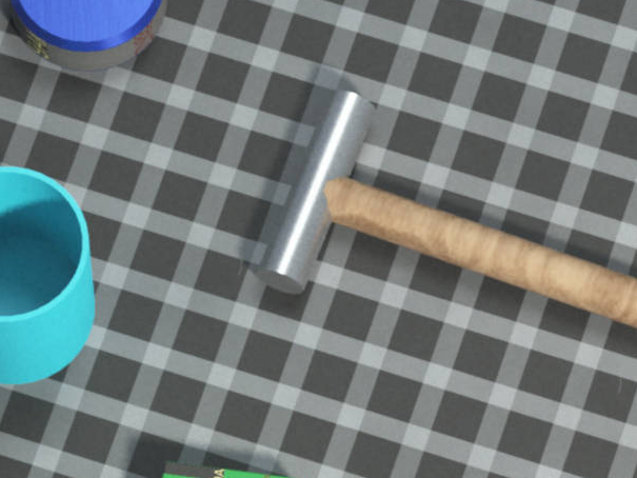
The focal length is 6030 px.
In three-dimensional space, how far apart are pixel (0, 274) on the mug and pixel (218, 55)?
0.17 meters
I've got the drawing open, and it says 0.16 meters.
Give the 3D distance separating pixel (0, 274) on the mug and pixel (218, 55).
0.16 meters
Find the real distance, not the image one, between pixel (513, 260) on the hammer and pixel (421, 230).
0.05 meters
